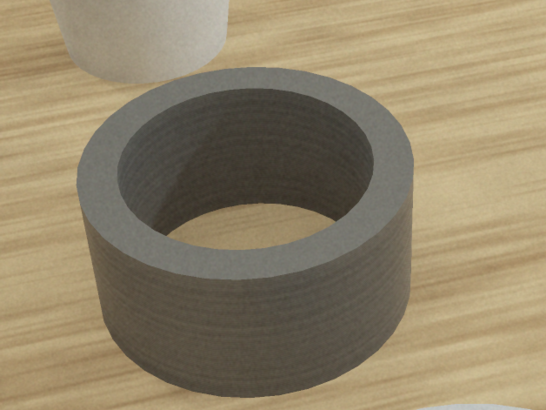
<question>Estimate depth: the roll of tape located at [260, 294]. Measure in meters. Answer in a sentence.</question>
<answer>Its depth is about 0.352 m.</answer>
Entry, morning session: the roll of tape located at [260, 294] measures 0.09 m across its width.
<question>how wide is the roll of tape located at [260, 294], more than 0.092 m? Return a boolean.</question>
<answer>False</answer>
